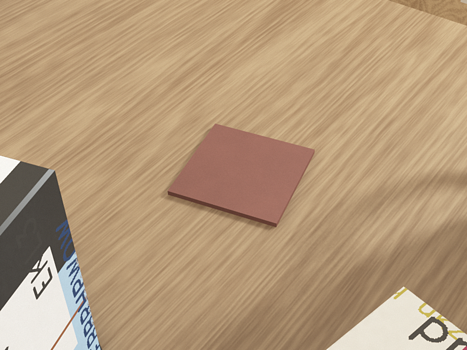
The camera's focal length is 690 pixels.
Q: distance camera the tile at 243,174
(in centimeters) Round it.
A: about 34cm
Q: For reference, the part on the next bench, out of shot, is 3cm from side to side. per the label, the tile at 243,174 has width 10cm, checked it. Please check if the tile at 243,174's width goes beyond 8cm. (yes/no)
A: yes
